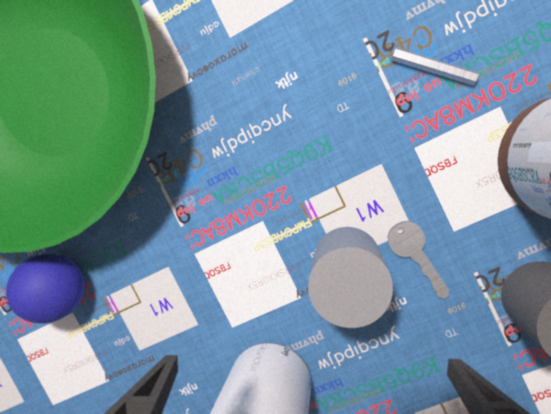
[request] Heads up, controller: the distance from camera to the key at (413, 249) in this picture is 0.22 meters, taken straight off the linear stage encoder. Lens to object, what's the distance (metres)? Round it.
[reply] 0.22
